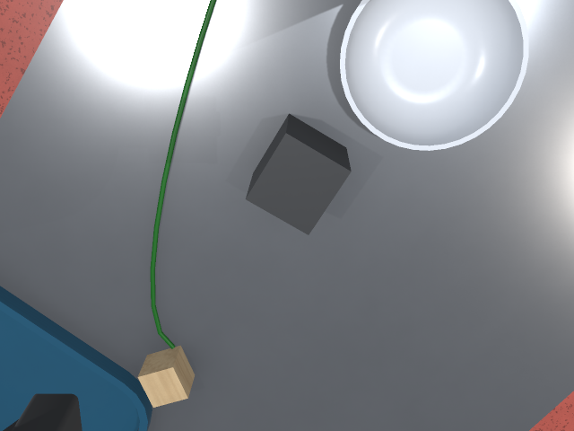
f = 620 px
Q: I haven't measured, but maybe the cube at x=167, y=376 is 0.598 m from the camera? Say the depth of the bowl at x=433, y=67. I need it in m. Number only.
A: 0.373
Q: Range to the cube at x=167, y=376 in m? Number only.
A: 0.433
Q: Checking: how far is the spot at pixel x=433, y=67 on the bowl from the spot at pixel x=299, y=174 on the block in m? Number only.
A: 0.106
